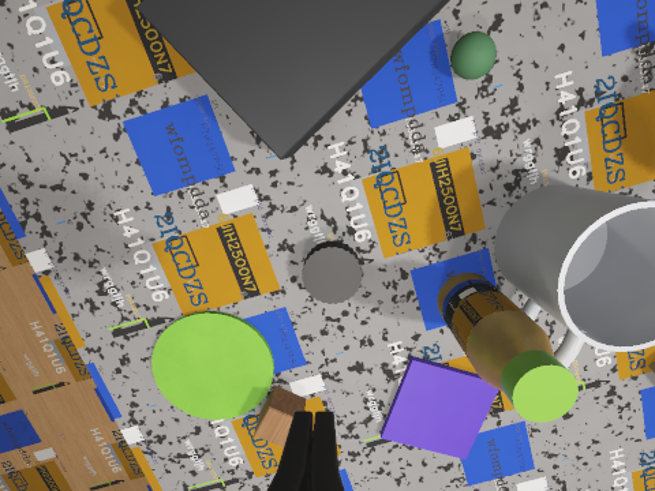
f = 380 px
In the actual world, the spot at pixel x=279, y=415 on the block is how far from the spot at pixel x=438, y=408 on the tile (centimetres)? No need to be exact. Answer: The Euclidean distance from the spot at pixel x=279, y=415 on the block to the spot at pixel x=438, y=408 on the tile measures 12 cm.
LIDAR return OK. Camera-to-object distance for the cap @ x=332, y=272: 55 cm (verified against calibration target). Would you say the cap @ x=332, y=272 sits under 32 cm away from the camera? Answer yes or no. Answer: No
